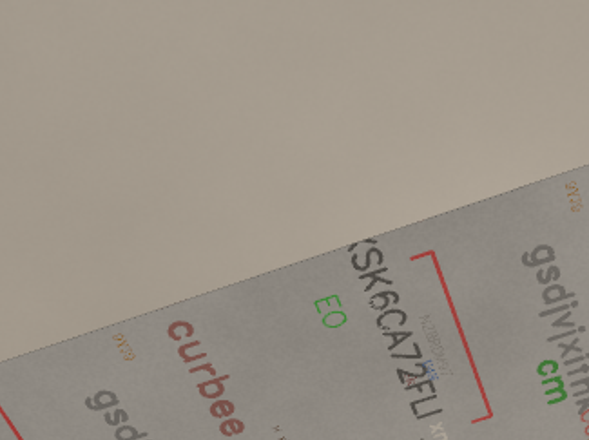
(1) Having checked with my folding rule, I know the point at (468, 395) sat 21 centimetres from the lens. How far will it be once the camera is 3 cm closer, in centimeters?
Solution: 18 cm
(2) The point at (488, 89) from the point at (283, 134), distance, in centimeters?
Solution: 3.8 cm
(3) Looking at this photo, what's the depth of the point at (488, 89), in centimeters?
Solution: 17.5 cm
